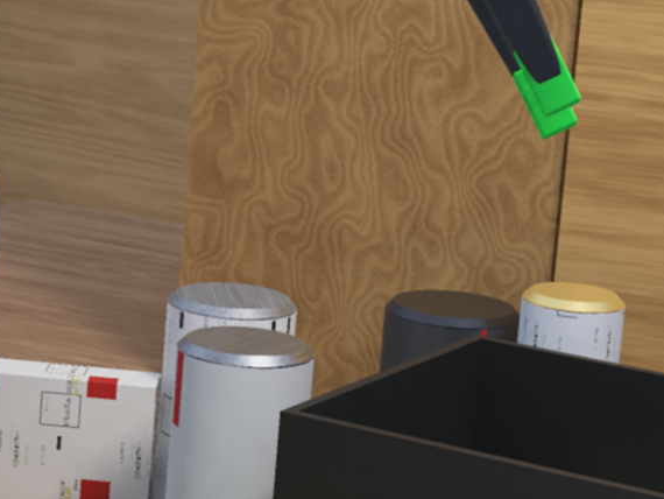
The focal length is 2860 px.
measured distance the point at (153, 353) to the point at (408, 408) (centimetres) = 49
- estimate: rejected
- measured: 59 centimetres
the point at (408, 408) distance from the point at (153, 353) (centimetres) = 59
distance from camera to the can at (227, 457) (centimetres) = 162
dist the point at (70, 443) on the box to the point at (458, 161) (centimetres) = 34
